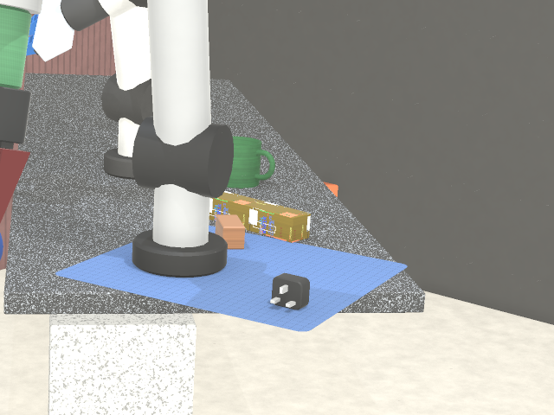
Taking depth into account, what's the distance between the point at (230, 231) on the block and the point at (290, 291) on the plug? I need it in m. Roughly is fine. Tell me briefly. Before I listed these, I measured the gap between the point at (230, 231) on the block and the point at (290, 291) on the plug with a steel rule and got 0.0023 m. About 0.3 m, going by the photo. Is 0.0023 m a typo?
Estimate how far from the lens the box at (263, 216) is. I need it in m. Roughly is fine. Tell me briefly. Around 1.9 m.
